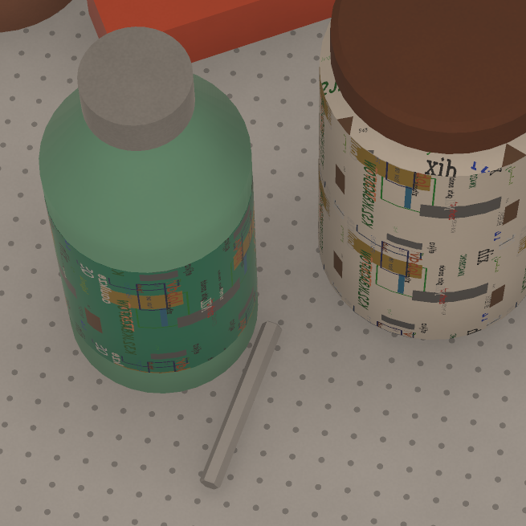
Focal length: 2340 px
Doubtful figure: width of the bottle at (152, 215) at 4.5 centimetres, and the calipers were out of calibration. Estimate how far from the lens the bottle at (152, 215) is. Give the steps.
Actual size ≈ 5.7 cm
Endpoints: (48, 217), (253, 202)
Size in the image = √((253 - 48)² + (217 - 202)²) = 206 px
Distance from the camera = focal length · actual size / size in the image = 2340 · 5.7 / 206 = 64.7 cm
